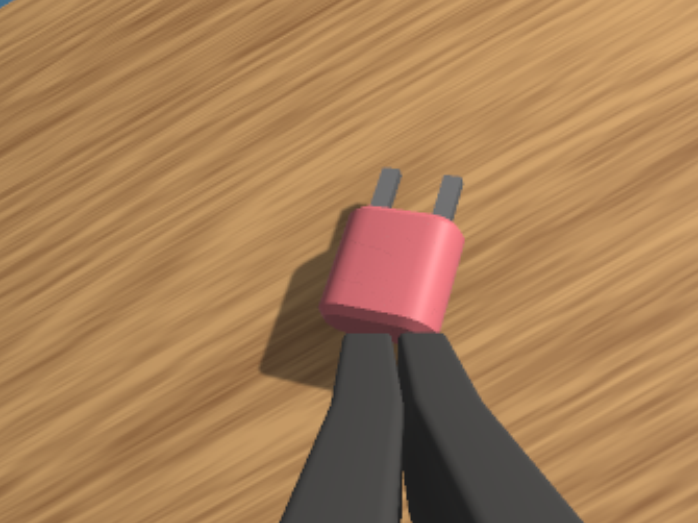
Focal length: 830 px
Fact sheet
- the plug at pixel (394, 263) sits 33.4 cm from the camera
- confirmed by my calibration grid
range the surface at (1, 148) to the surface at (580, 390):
33.6 cm
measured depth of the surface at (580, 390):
32.1 cm
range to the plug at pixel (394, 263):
33.4 cm
